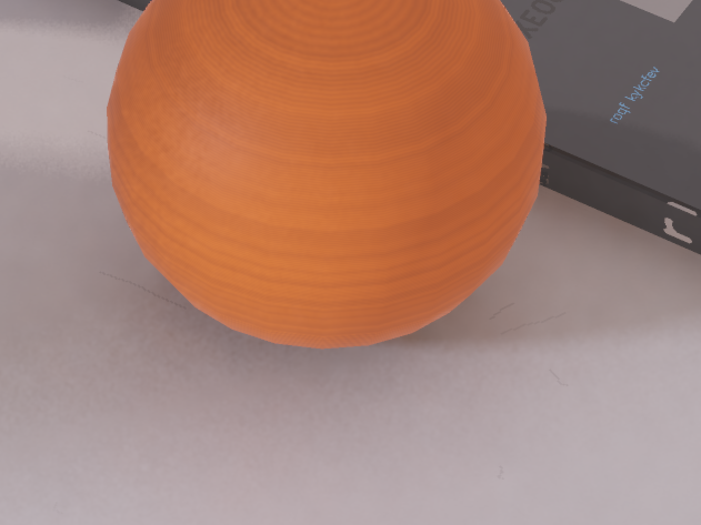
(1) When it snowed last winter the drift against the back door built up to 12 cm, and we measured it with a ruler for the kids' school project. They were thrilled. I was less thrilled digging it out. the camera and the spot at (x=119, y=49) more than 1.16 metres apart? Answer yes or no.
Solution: No.
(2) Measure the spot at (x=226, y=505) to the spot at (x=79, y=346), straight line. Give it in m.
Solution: 0.047 metres.
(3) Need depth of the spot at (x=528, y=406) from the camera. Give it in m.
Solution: 0.672 metres.
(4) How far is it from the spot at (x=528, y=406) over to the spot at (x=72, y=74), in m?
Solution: 0.123 metres.
